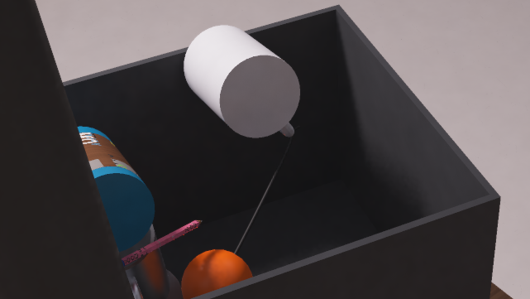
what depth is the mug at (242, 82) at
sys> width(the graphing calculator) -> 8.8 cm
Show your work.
Real size ≈ 7.1 cm
Edge pixels: (220, 118), (270, 51)
Size in the image = √((270 - 220)² + (118 - 51)²) = 84 px
Focal length ≈ 1090 px
Depth = focal length × real size / size in the image = 1090 × 7.1 / 84 = 92.1 cm
